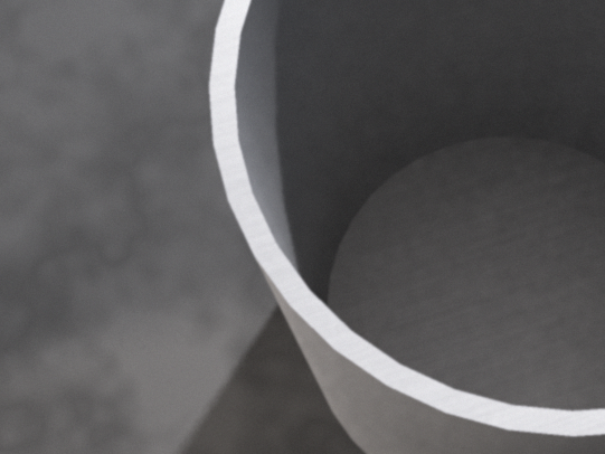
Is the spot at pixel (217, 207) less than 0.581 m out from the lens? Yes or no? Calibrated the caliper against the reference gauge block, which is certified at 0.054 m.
yes
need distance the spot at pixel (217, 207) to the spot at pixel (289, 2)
0.075 m
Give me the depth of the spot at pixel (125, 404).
0.442 m
